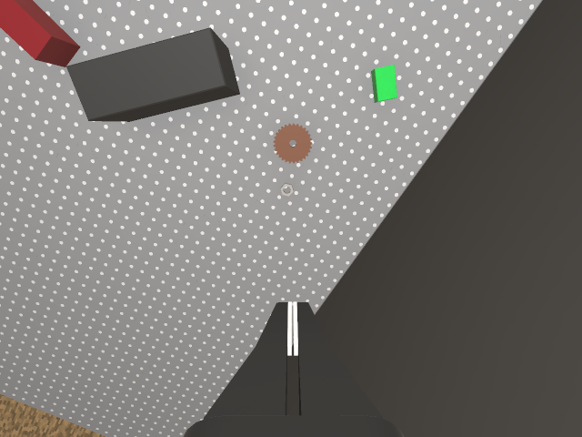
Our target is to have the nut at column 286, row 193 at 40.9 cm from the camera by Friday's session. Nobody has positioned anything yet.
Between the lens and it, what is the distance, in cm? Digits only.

41.7

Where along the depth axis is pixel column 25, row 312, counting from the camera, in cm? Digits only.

48.9

